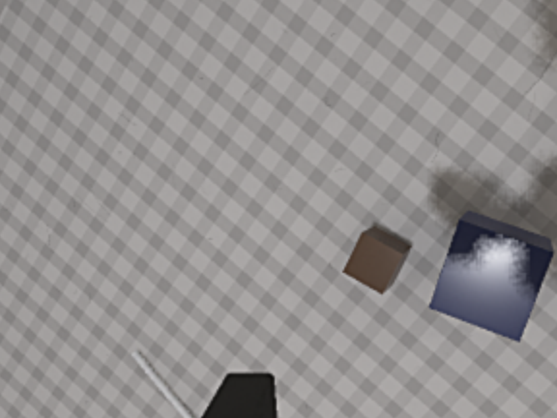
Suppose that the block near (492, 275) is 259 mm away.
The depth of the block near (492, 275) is 259 mm.
